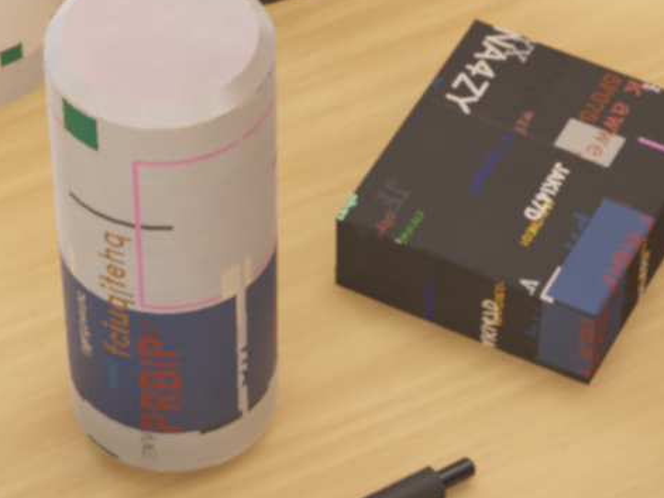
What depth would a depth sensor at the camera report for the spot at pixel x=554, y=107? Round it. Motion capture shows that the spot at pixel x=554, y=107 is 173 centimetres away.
173 centimetres
